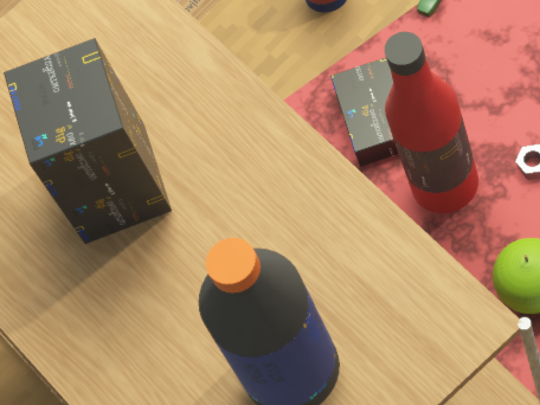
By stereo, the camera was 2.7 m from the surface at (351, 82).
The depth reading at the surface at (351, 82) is 2.7 m.
